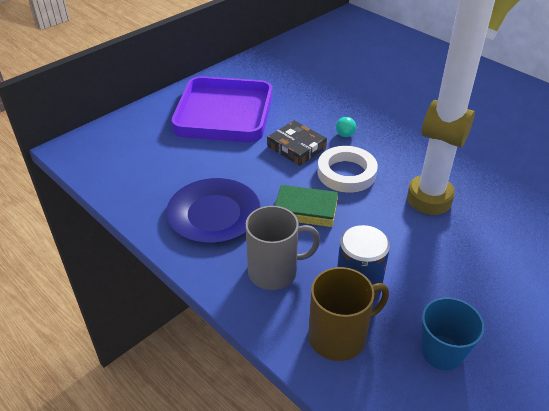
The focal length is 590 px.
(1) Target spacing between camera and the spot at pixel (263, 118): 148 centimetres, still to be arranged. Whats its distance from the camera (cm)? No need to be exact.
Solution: Roughly 125 centimetres.
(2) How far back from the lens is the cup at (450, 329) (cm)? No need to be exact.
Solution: Roughly 86 centimetres.
